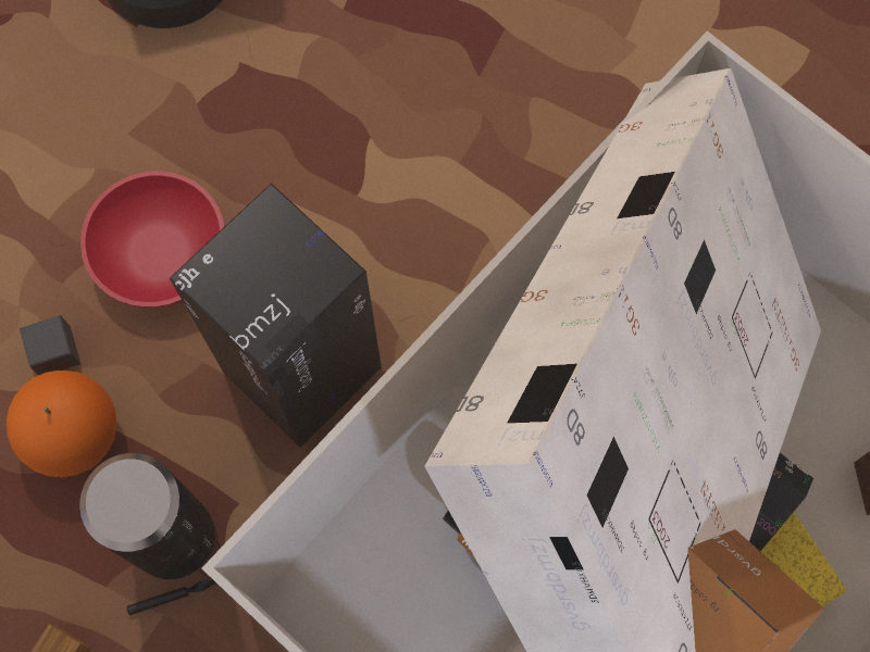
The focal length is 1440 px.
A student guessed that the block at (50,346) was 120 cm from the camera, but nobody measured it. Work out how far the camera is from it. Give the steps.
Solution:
True size ≈ 2.9 cm
Opposite edges: (26, 352), (72, 339)
Size in the image = sqrt((72 - 26)^2 + (352 - 339)^2) = 48 px
Depth = focal length * true size / size in the image = 1440 * 2.9 / 48 = 87.0 cm
